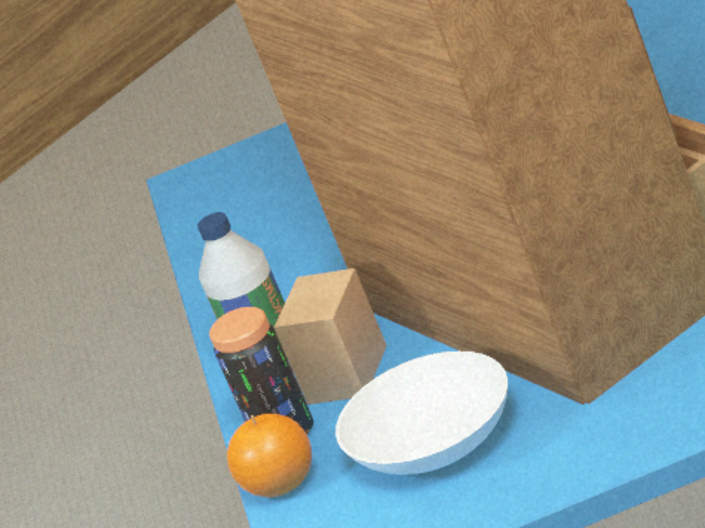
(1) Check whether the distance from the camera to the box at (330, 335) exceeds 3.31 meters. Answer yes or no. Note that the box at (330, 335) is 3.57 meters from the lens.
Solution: yes
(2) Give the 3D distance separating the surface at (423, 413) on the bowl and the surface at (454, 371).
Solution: Straight line: 0.05 meters.
